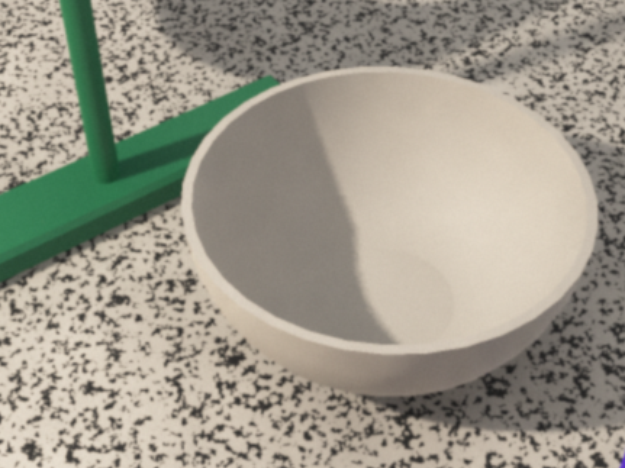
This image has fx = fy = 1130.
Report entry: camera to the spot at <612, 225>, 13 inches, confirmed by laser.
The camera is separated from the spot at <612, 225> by 13 inches.
